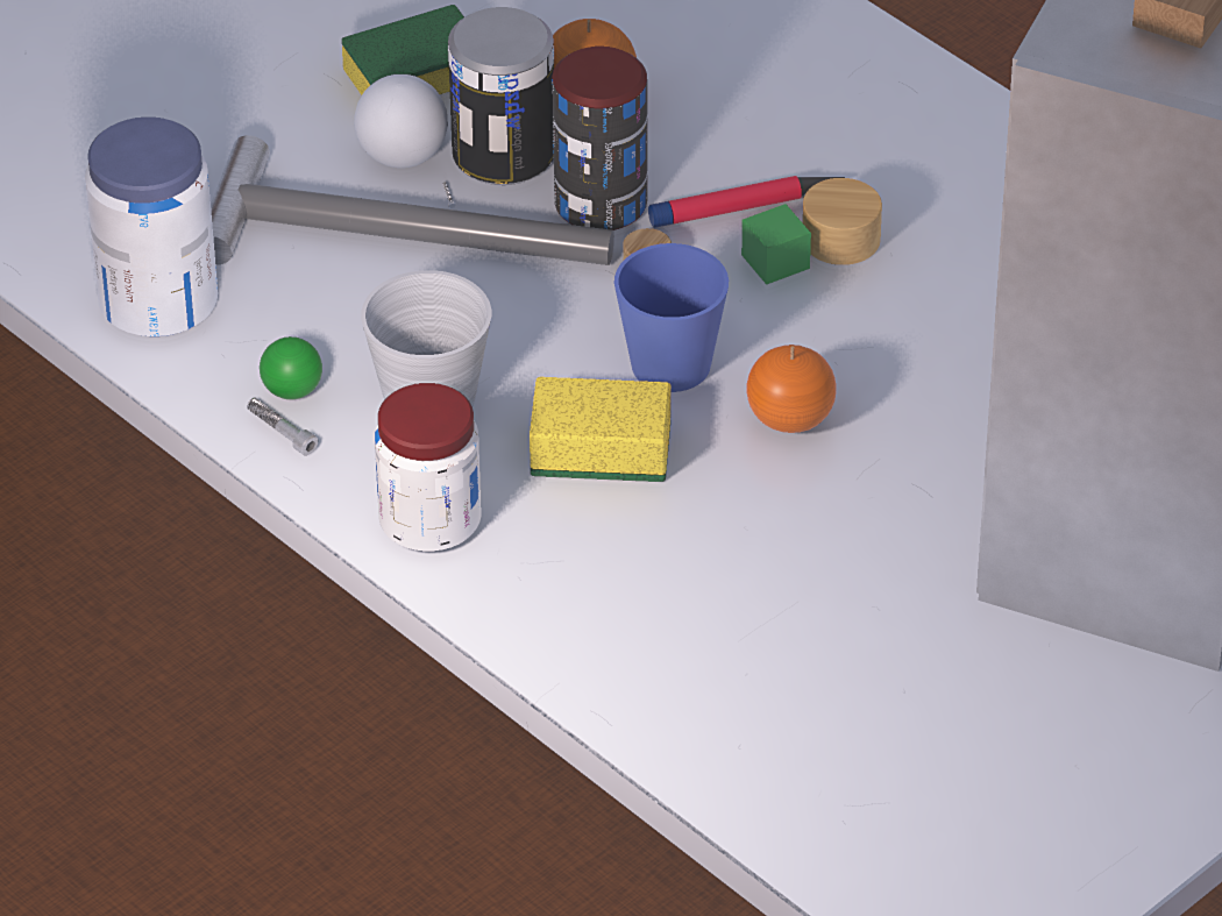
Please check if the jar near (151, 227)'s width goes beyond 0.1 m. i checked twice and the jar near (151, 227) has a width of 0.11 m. Yes.
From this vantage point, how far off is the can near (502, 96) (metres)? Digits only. 4.6
